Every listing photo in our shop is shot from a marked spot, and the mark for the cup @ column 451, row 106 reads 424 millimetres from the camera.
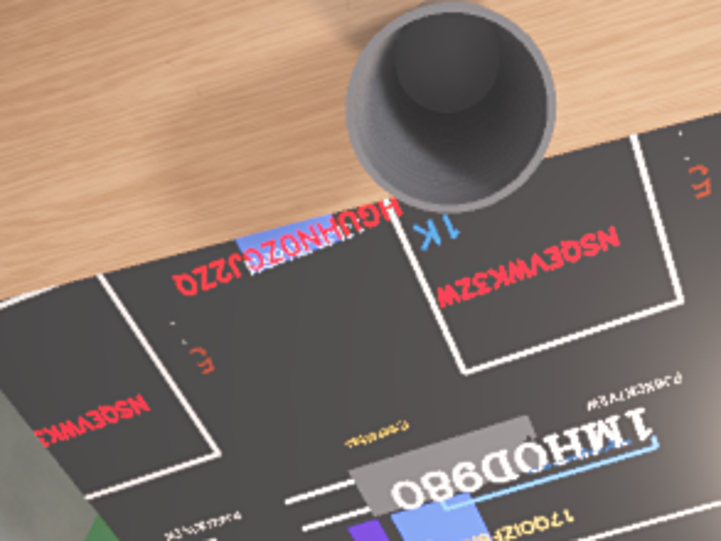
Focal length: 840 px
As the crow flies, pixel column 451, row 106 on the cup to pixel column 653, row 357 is 194 millimetres.
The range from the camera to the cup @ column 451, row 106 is 424 millimetres.
